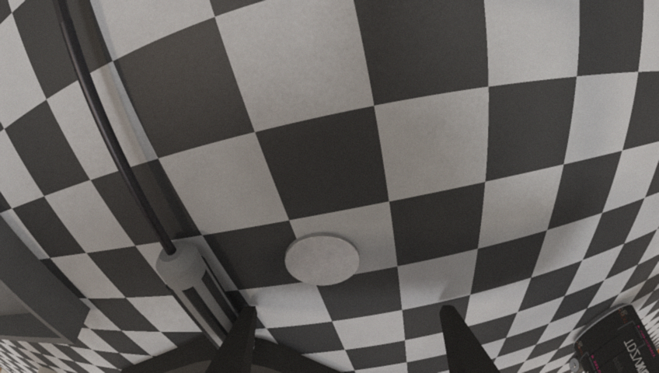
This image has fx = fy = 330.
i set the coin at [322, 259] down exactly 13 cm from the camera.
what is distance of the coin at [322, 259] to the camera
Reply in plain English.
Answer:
That's 13 cm.
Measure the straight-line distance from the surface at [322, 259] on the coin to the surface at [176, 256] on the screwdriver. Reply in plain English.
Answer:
5.8 cm
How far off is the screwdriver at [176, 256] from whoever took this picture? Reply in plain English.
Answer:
It's 11.3 cm away.
